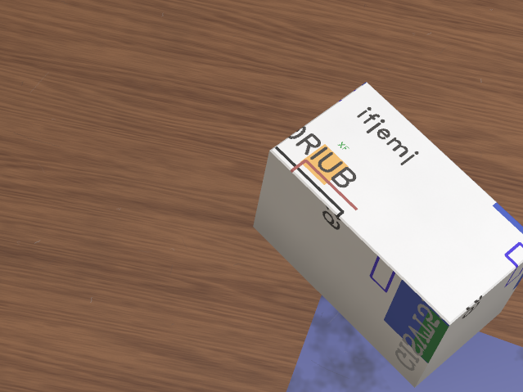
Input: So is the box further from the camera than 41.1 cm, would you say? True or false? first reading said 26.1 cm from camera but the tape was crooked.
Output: True
